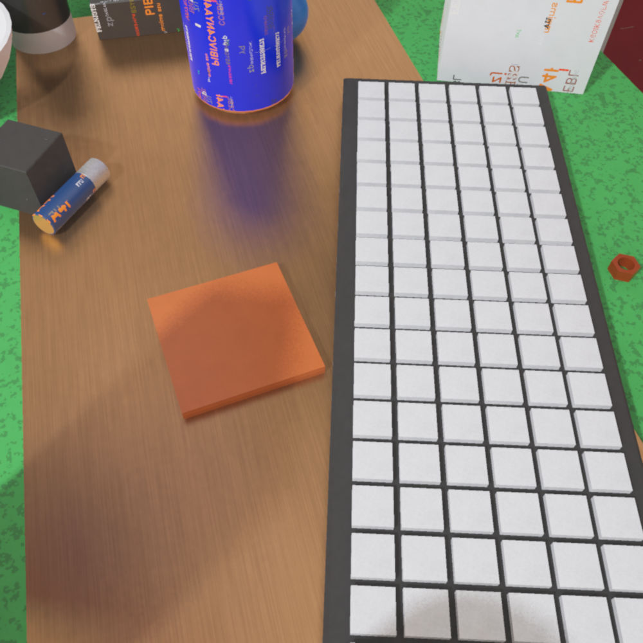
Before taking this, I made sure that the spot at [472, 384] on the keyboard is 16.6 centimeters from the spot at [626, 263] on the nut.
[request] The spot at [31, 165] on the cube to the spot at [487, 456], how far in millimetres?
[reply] 348
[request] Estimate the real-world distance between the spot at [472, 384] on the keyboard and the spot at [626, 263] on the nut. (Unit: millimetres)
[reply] 166
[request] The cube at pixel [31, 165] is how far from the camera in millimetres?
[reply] 448
